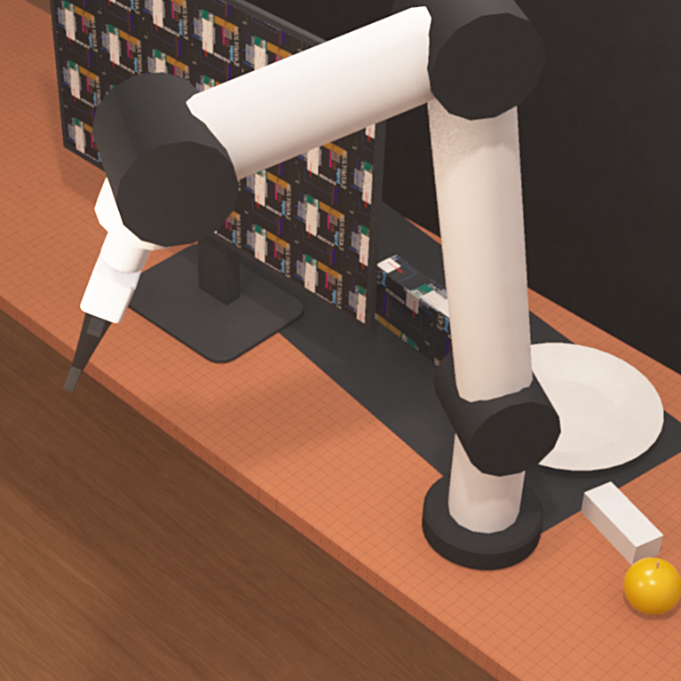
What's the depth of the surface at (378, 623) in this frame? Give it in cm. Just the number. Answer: 274
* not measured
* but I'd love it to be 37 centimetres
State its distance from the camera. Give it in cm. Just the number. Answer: 274
